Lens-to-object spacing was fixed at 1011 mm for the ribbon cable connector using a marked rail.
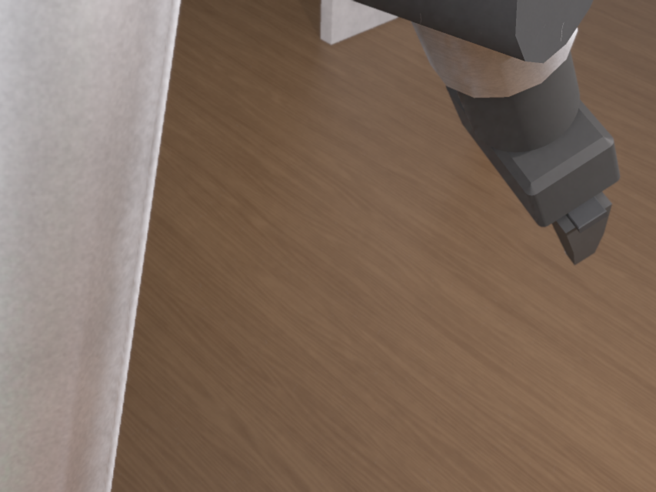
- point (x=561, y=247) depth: 2001 mm
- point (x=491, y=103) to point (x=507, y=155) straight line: 44 mm
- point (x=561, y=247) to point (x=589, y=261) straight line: 67 mm
